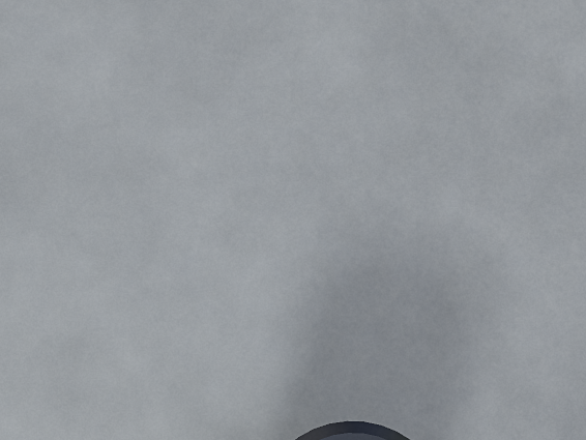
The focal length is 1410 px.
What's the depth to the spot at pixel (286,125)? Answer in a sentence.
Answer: Along the camera's viewing axis, the spot at pixel (286,125) is 612 mm out.
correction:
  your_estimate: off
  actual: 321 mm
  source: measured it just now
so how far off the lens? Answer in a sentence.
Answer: The range from the camera to the spot at pixel (286,125) is 321 mm.
